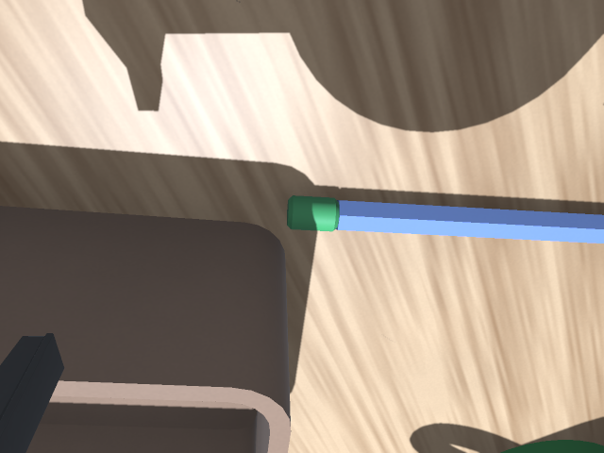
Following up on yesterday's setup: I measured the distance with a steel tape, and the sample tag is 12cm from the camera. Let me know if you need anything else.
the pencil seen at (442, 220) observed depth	14cm
